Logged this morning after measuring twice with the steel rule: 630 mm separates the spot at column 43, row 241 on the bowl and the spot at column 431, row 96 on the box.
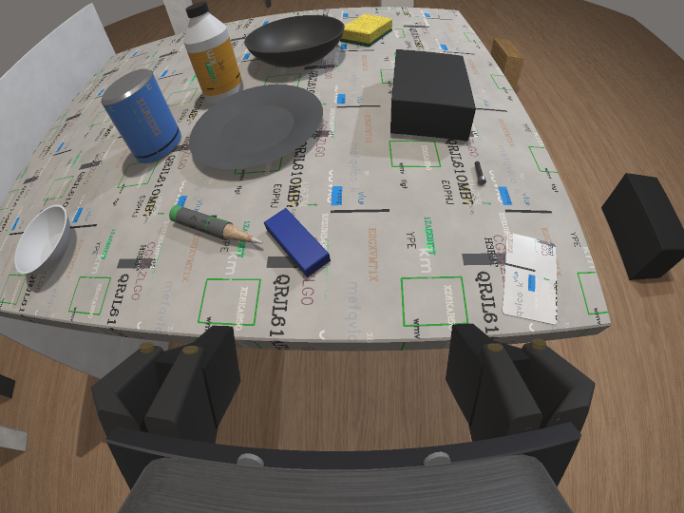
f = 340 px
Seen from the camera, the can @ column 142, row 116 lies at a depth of 404 mm.
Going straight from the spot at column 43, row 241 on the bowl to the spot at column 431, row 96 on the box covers 630 mm.
